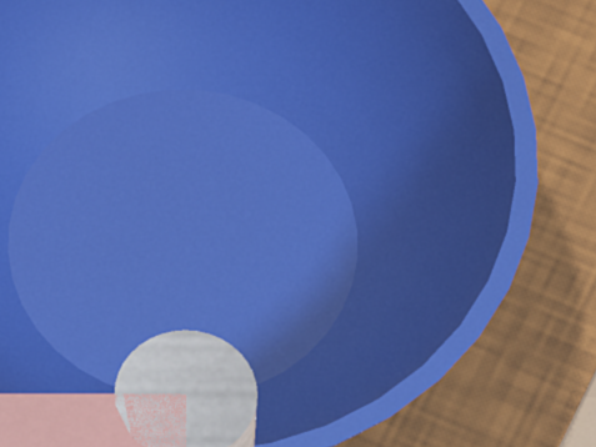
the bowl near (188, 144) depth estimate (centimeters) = 59.8
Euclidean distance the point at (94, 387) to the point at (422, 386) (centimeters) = 5.2
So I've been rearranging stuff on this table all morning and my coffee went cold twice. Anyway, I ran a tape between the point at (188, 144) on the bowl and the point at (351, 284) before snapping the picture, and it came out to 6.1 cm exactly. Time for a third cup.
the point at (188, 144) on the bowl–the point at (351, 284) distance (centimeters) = 6.1
